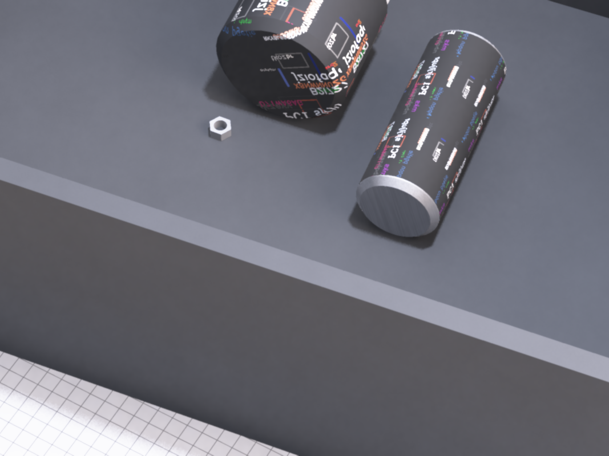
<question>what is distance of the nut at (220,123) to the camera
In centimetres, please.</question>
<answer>In camera coordinates, the nut at (220,123) has a depth of 136 centimetres.</answer>
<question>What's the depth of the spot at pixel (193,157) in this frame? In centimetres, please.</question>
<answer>The range from the camera to the spot at pixel (193,157) is 134.7 centimetres.</answer>
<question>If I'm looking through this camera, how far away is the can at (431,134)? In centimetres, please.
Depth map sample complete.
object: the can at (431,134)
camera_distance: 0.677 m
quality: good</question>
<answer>The camera depth at the can at (431,134) is 67.7 centimetres.</answer>
